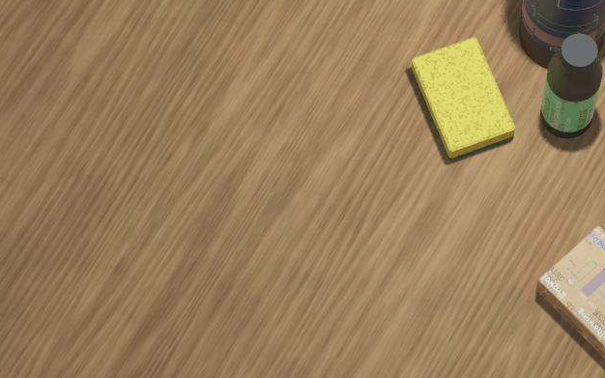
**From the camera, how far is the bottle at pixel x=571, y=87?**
The range from the camera to the bottle at pixel x=571, y=87 is 6.3 feet.

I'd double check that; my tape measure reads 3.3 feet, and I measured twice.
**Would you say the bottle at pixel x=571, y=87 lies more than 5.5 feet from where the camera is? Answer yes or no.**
no

